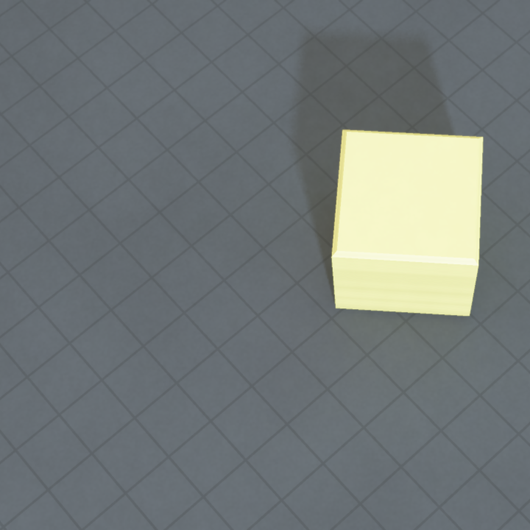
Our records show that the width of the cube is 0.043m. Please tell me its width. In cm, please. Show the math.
Physical size = 4.3 cm (your figure)
There's nothing to calculate: the width is 4.3 cm.
